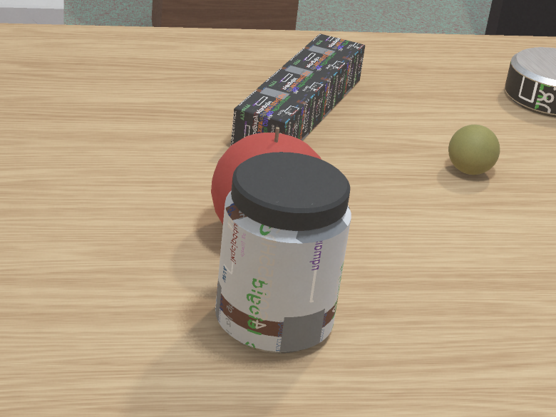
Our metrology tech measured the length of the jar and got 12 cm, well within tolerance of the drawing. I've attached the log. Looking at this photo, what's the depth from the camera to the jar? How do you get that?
True size ≈ 12.0 cm (as stated)
Edge pixels: (274, 352), (293, 152)
Size in the image = √((293 - 274)² + (352 - 152)²) = 201 px
Focal length ≈ 1080 px
Depth = focal length × true size / size in the image = 1080 × 12.0 / 201 = 64.5 cm
